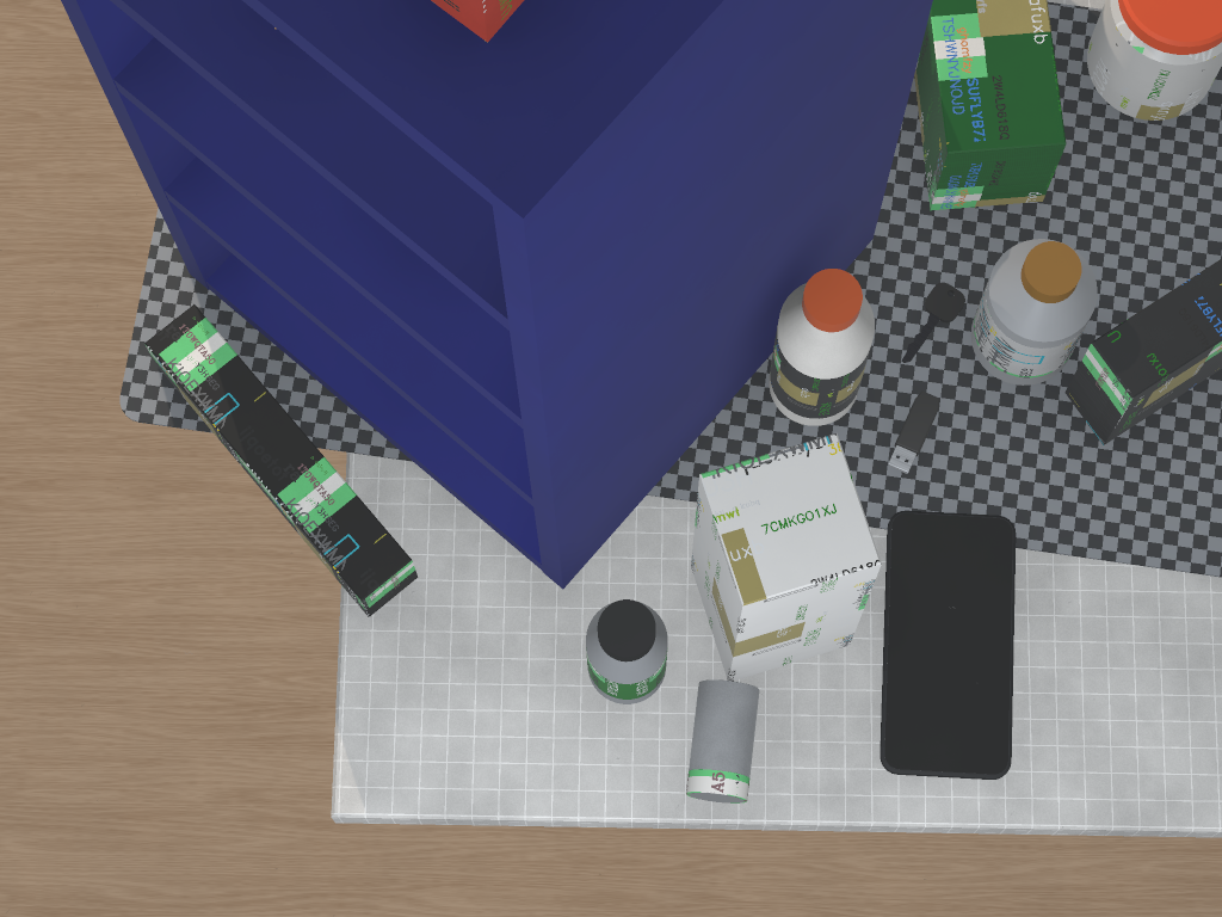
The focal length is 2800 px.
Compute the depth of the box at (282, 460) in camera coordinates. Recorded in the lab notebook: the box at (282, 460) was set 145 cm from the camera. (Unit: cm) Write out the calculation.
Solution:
Depth = 145.0 cm (from the question)
So the depth is 145.0 cm.
